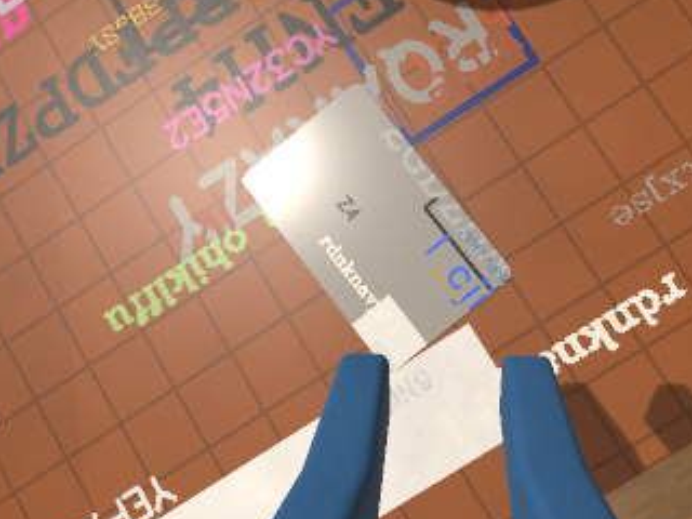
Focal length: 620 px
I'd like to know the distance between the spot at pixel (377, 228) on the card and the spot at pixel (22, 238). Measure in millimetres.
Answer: I'd say 133 mm.
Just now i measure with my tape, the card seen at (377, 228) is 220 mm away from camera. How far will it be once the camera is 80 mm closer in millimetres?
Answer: That would be 140 mm.
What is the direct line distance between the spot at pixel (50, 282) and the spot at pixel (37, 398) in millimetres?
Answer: Straight line: 44 mm.
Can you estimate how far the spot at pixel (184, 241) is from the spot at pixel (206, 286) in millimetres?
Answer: I get 19 mm.
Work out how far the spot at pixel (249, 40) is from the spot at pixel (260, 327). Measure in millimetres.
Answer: 106 mm
